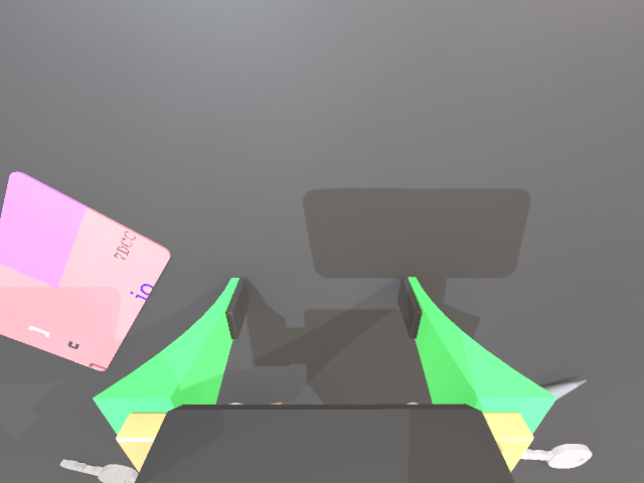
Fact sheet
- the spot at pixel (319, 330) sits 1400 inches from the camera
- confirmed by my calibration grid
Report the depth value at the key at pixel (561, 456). About 7.1 inches.
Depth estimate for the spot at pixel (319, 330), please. About 5.1 inches, going by the photo. Is 1400 inches a typo?
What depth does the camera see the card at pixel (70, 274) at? Approximately 4.4 inches.
